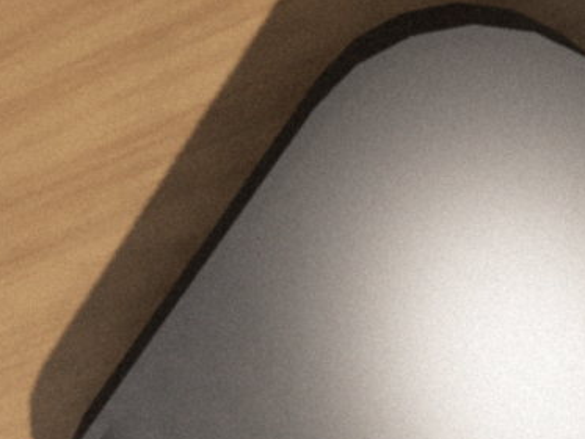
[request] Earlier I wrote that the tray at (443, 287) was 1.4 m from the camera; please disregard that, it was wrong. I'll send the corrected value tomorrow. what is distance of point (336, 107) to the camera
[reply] approximately 0.121 m
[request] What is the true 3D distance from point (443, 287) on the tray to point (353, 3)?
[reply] approximately 0.056 m
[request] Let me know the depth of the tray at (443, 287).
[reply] approximately 0.15 m
